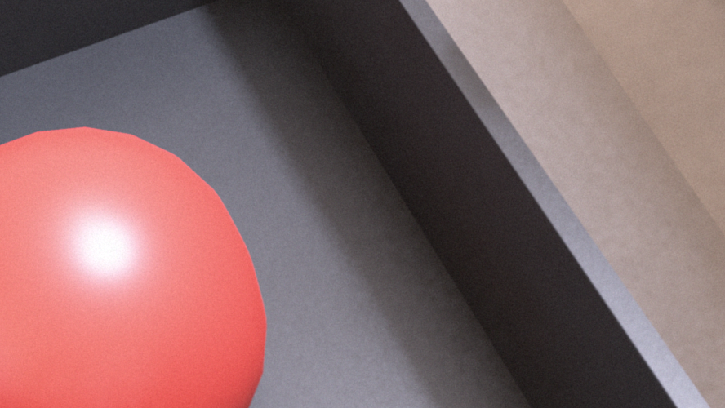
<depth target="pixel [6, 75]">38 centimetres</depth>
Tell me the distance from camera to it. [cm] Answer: 38 centimetres
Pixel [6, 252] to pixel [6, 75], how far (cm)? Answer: 12.9 centimetres
